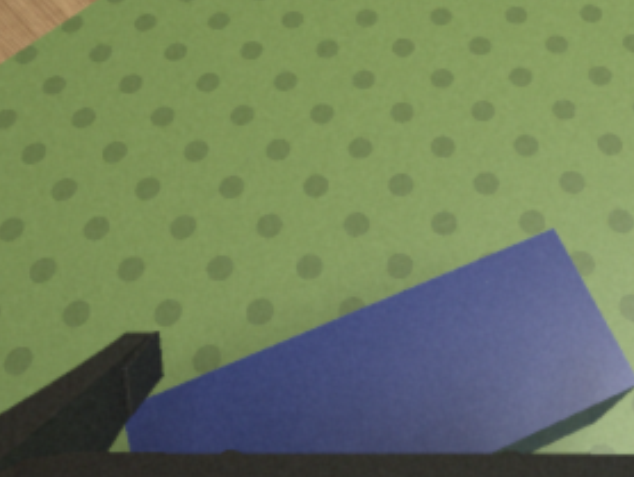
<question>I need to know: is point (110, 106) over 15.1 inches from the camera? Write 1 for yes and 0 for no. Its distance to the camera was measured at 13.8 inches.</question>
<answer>0</answer>
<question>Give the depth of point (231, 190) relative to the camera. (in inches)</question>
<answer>12.7 inches</answer>
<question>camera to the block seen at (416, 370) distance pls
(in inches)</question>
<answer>8.2 inches</answer>
